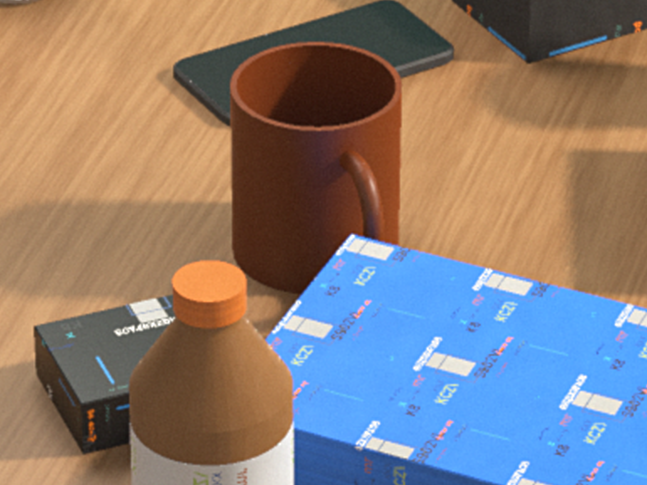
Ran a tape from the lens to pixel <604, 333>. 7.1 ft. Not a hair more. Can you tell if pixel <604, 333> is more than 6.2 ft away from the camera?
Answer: yes
